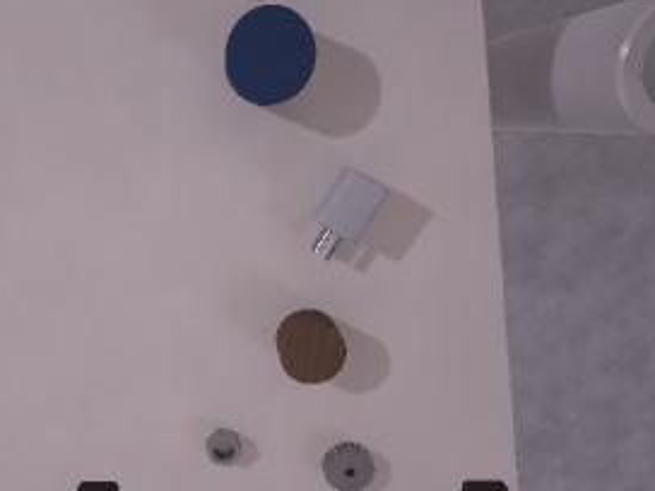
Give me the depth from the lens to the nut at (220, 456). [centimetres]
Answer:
46.2 cm.
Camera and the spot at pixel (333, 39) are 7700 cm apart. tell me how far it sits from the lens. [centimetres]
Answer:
About 42.7 cm, going by the photo. Is 7700 cm a typo?
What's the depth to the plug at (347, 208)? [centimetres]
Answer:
41.4 cm.
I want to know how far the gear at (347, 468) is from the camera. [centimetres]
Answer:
47.5 cm.
